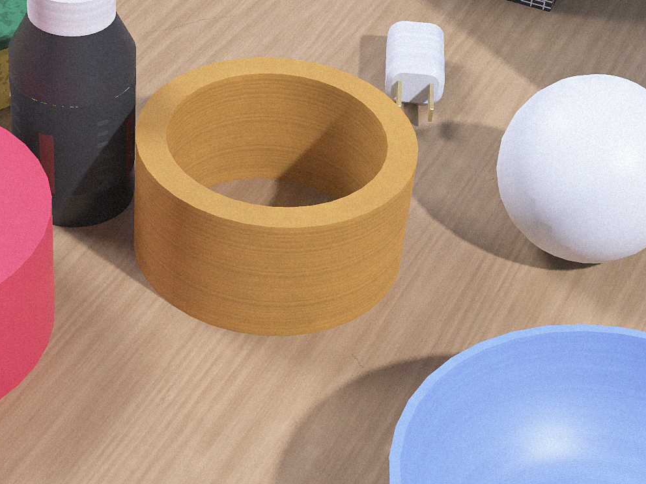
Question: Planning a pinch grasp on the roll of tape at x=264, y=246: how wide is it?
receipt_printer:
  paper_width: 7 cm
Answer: My estimate is 9.3 cm.

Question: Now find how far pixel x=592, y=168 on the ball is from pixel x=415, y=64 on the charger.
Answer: ~12.3 cm

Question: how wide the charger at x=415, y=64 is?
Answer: My estimate is 2.3 cm.

